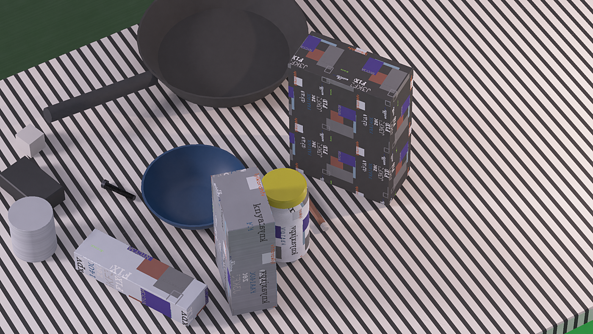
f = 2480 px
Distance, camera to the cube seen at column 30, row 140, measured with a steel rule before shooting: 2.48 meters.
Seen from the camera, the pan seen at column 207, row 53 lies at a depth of 2.58 meters.
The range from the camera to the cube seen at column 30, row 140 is 2.48 meters.
